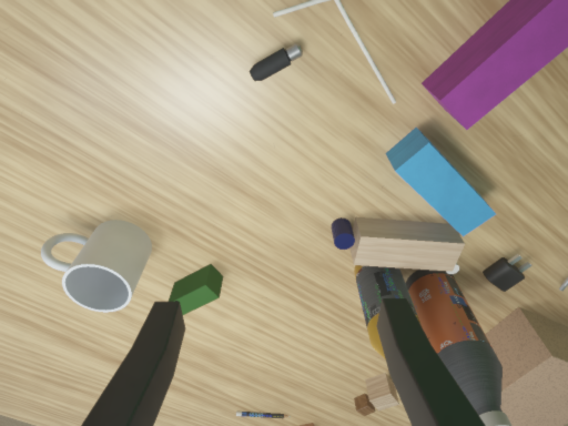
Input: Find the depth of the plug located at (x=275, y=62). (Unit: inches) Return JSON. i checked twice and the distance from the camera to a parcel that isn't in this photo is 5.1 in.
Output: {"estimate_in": 13.5}
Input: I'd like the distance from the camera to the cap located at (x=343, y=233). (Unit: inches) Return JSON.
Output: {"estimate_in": 17.1}
